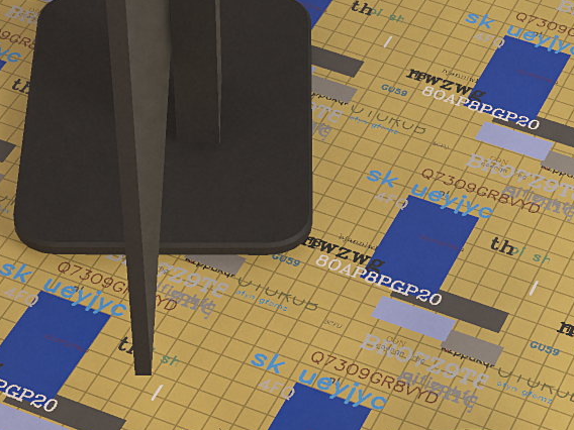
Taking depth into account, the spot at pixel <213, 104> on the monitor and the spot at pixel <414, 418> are 23 centimetres apart.
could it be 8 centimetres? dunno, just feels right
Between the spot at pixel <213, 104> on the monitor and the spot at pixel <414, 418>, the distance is 23 centimetres.
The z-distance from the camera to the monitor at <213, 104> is 124 centimetres.
